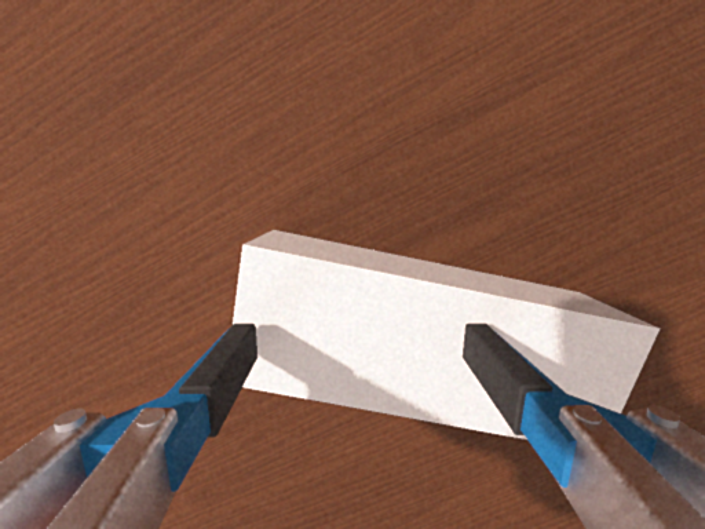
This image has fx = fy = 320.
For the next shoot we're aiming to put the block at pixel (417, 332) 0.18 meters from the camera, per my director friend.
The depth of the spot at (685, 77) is 0.13 meters.
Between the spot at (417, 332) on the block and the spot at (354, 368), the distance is 0.03 meters.
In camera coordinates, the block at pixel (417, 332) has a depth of 0.11 meters.
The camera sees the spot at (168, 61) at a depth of 0.13 meters.
